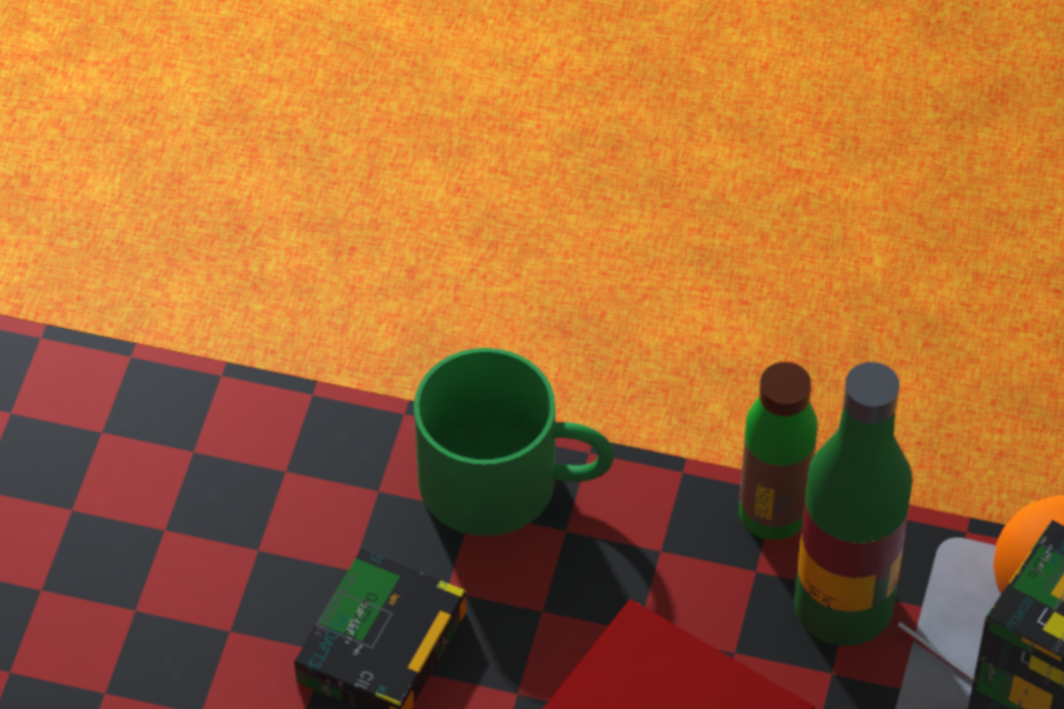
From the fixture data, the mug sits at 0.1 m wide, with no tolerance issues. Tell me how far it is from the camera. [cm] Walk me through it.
True size ≈ 10.0 cm (as stated)
Edge pixels: (419, 485), (553, 397)
Apparent size = √((553 - 419)² + (485 - 397)²) = 160 px
Focal length ≈ 3680 px
Depth = focal length · true size / apparent size = 3680 · 10.0 / 160 = 230.0 cm
